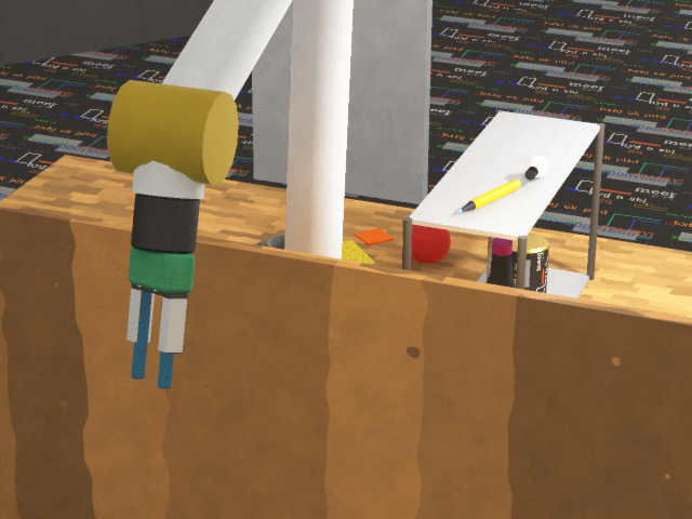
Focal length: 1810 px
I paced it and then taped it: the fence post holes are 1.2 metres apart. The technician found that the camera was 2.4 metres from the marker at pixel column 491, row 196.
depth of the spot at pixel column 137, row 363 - 1.9 metres.
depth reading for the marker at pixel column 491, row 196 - 2.4 metres.
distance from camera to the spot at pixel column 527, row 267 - 2.6 metres.
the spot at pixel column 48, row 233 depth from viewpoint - 2.2 metres.
